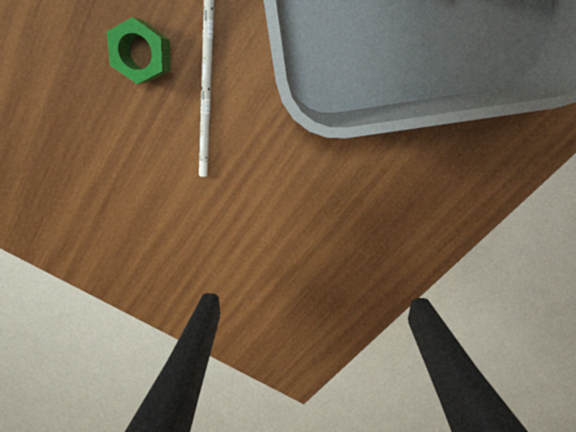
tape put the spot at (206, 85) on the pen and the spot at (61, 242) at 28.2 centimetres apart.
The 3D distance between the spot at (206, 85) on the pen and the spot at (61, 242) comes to 28.2 centimetres.
